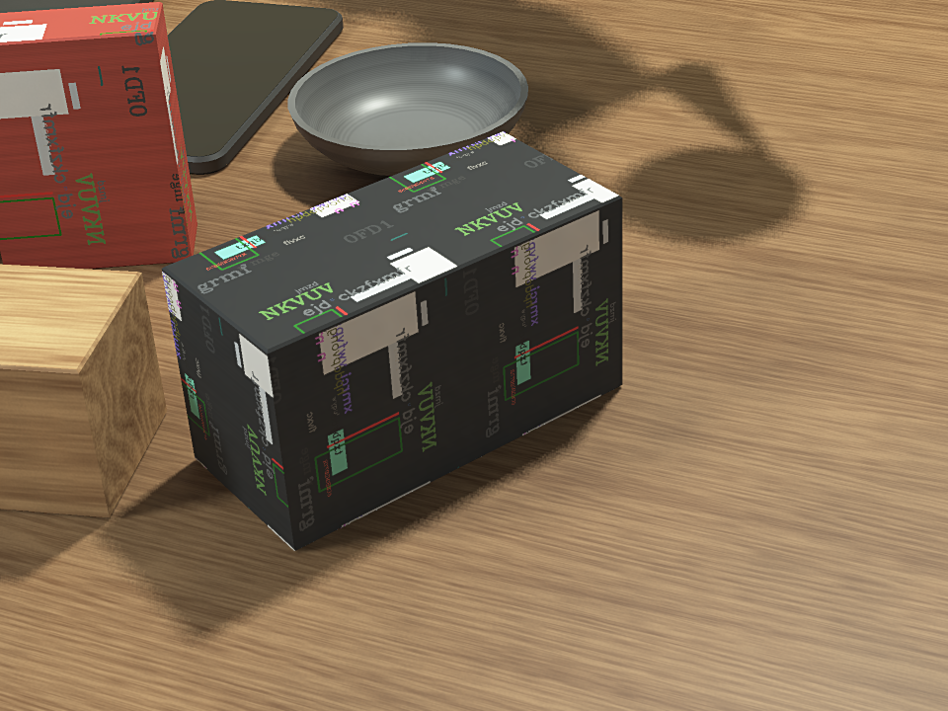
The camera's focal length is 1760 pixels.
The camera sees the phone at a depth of 30.7 inches.
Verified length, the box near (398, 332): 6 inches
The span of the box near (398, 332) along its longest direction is 6 inches.
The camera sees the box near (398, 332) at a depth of 21 inches.
